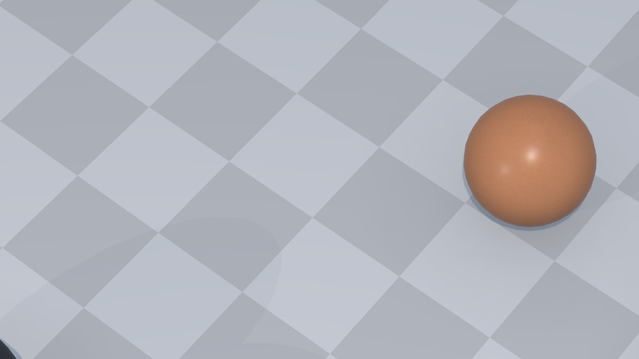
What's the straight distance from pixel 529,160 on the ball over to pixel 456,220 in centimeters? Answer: The distance is about 4.4 cm.
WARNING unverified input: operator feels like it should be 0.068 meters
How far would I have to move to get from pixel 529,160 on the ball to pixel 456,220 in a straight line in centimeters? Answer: I get 4.4 cm.
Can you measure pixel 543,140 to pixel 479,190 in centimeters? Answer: approx 2.7 cm
